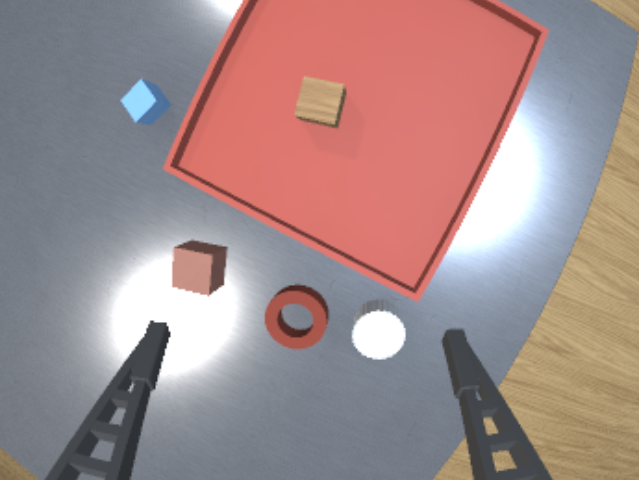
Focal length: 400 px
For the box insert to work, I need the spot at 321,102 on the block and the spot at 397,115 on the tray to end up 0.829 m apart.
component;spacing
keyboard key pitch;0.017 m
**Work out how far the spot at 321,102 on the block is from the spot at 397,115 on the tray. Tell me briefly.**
Just about 0.068 m.

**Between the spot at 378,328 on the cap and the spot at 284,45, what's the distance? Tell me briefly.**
Roughly 0.254 m in a straight line.

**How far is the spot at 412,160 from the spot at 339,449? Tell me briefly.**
0.298 m

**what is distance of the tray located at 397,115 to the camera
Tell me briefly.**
Maybe 0.316 m.

